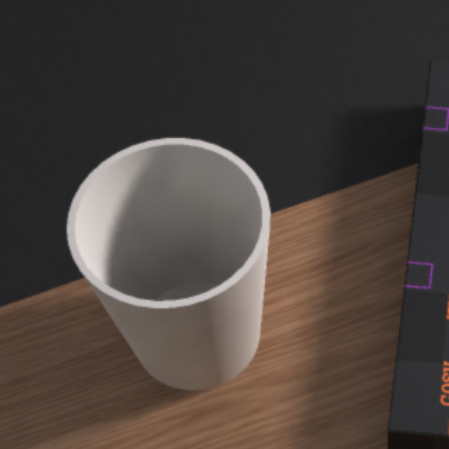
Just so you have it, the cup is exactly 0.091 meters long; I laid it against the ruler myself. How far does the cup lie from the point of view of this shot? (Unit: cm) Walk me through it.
Actual span = 9.1 cm (your figure)
Endpoints: (120, 150), (254, 353)
Span in pixels = sqrt((254 - 120)^2 + (353 - 150)^2) = 243 px
Focal length: about 1540 px
Distance from the camera = focal length * actual span / span in pixels = 1540 * 9.1 / 243 = 57.7 cm
